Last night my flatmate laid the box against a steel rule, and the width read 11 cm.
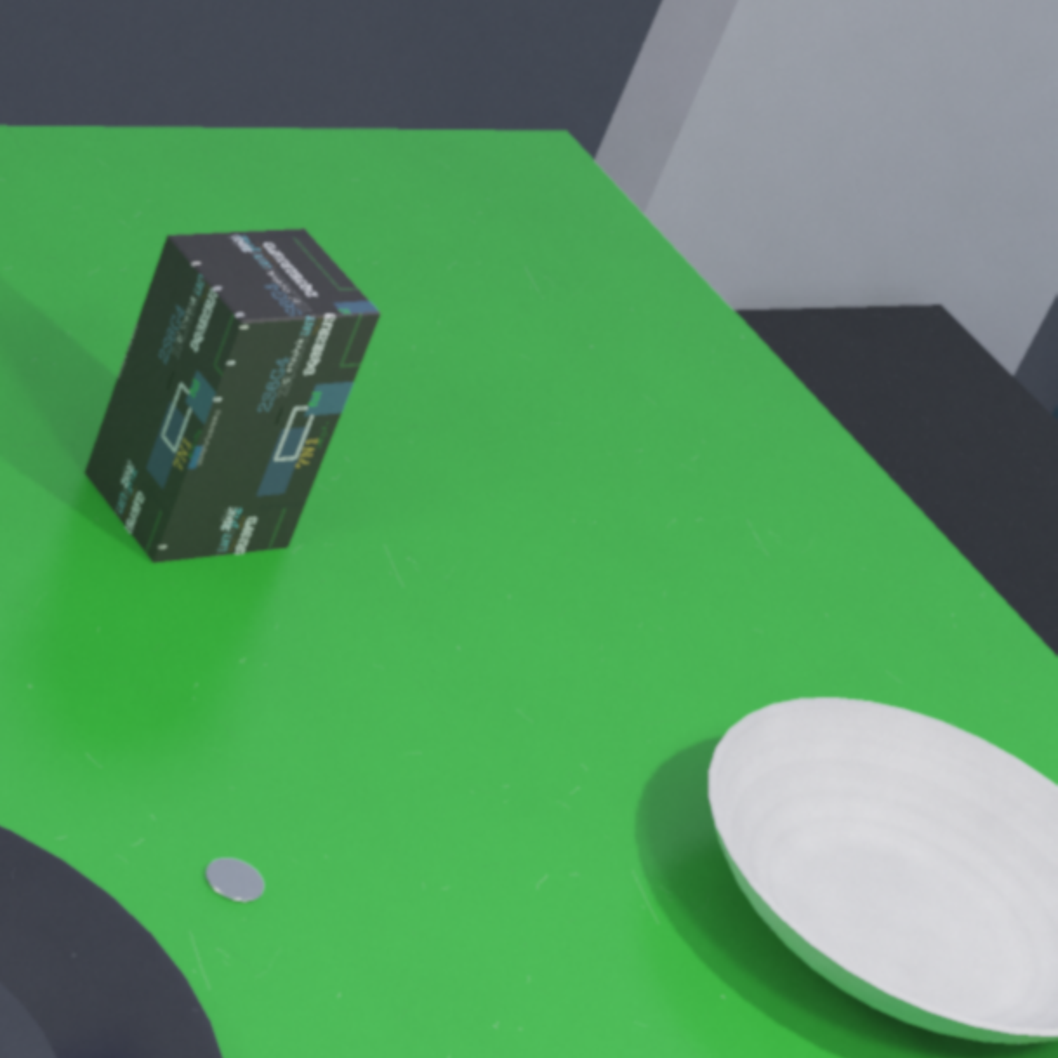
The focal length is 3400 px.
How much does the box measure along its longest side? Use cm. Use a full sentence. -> The true length of the box, not its pixel size, is 17 cm.
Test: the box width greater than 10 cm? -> yes
